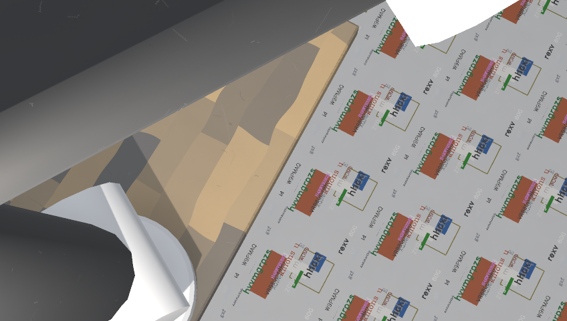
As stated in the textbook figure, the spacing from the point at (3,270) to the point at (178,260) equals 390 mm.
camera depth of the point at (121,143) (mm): 921
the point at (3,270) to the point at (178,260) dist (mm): 390
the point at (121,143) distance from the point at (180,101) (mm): 591
